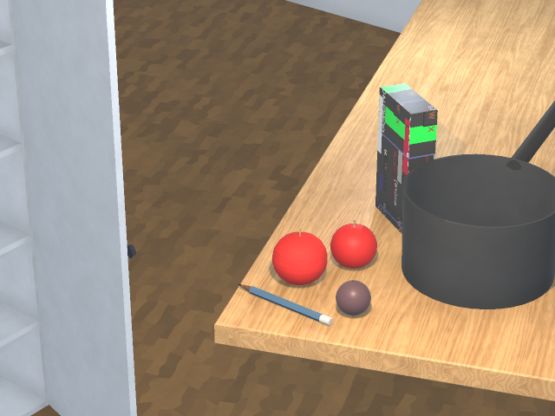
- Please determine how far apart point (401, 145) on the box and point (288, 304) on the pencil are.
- 0.28 m
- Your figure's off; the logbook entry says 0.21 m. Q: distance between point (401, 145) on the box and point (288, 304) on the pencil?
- 0.21 m
